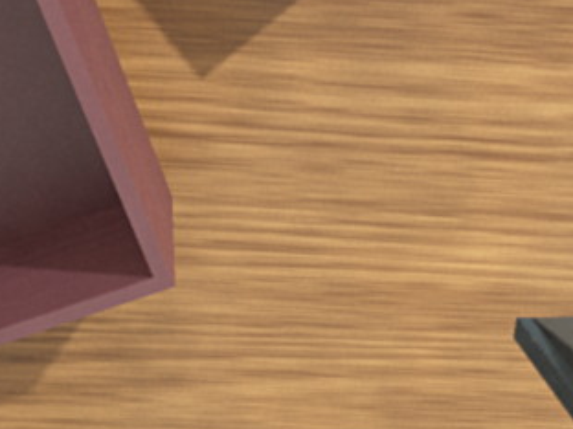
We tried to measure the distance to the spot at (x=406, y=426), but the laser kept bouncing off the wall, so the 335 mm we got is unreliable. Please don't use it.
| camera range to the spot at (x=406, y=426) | 328 mm |
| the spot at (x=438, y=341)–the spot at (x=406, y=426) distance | 39 mm |
